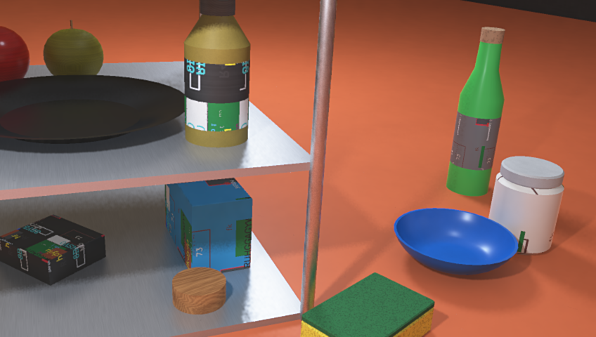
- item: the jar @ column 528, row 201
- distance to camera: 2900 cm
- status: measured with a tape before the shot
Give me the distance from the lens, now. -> 2900 cm can't be right. It looks like about 70.2 cm.
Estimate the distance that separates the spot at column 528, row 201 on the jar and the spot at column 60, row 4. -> 222.5 cm.
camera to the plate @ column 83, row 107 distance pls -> 62.7 cm.
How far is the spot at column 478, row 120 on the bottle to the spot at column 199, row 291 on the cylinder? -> 46.9 cm.
